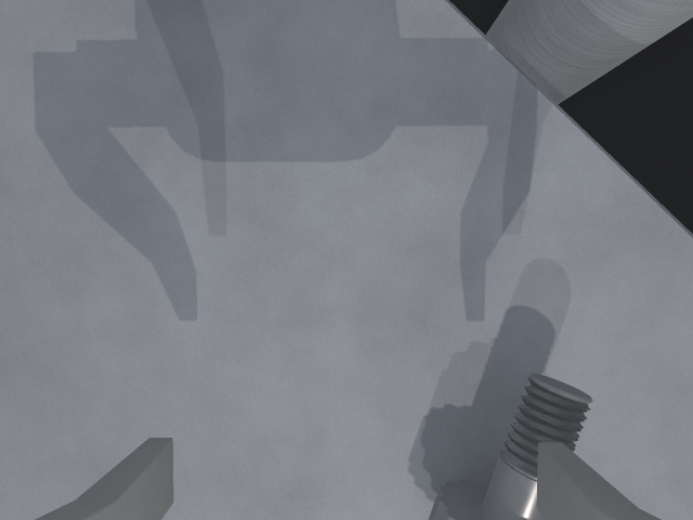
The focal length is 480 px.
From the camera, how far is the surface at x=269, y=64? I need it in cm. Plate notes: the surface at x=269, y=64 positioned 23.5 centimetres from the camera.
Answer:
23.5
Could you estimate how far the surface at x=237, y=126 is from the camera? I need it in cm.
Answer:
23.7
